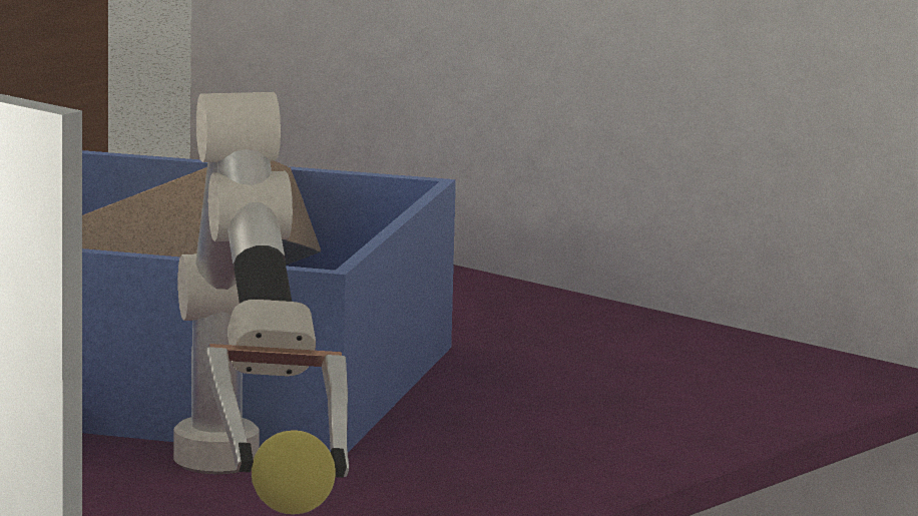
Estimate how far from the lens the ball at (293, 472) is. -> 308 cm
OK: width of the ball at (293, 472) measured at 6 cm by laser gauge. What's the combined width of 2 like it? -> 12 cm
